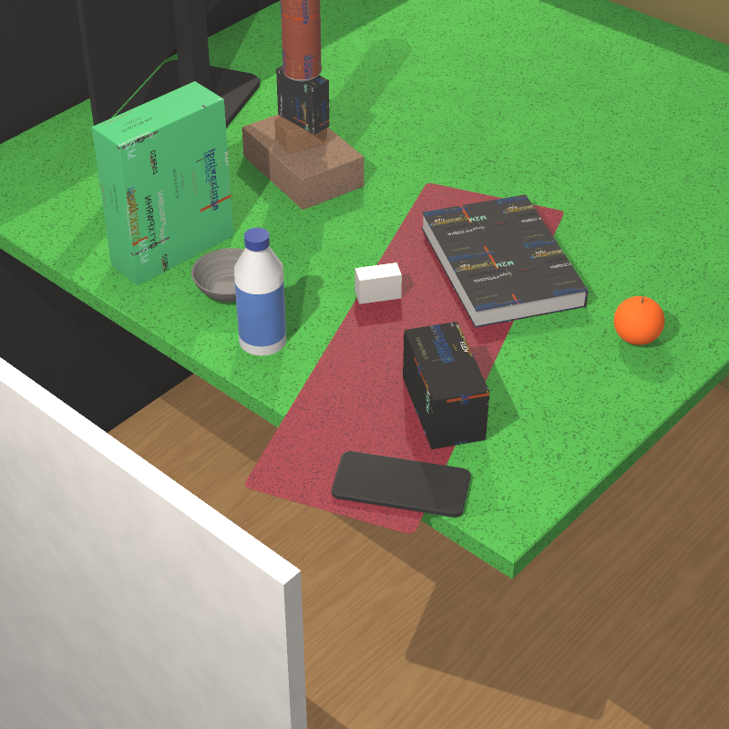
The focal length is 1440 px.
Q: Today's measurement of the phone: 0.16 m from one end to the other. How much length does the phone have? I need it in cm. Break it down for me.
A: True size = 16.0 cm, as given
So the length is 16.0 cm.
